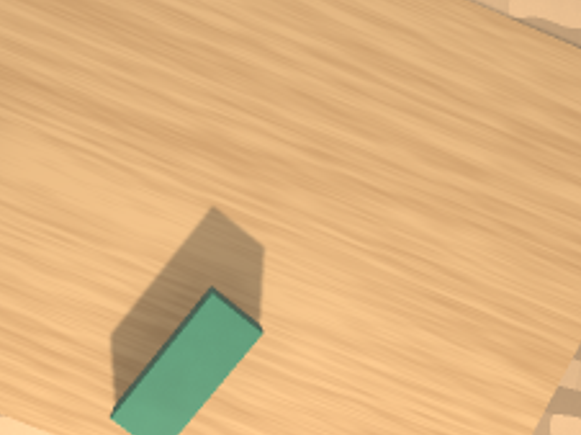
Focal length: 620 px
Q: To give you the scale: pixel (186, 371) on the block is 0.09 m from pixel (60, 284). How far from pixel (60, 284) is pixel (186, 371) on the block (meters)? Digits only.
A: 0.09
